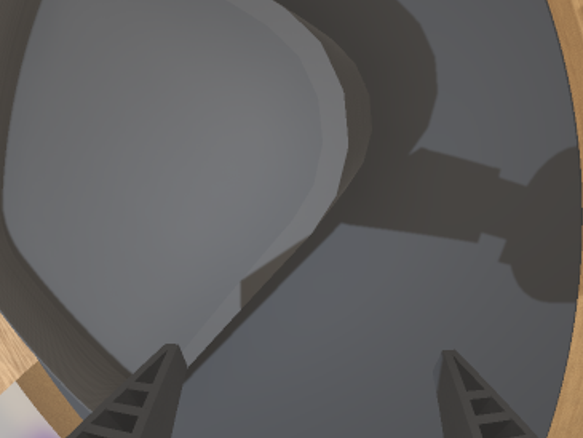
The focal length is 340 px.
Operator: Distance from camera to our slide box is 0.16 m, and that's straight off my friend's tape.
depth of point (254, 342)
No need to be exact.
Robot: About 0.19 m.
